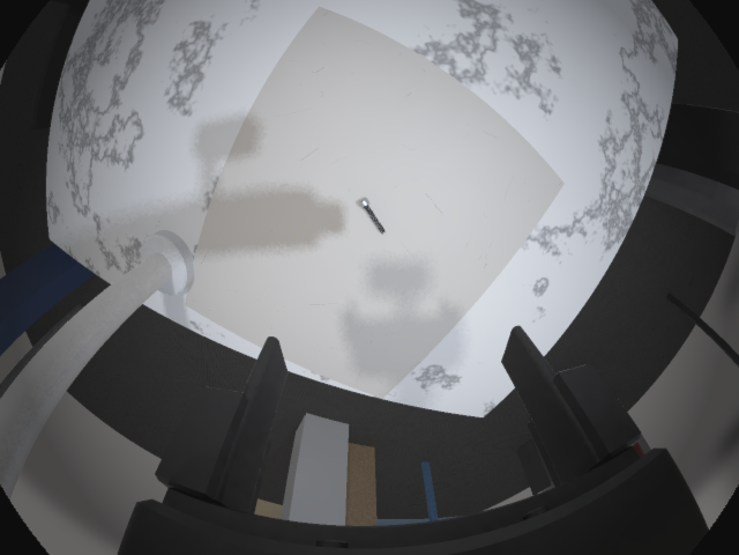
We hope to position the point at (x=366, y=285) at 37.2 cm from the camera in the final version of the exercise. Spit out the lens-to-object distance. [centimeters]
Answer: 31.2
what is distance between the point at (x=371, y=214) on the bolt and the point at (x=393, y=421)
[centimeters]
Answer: 165.4
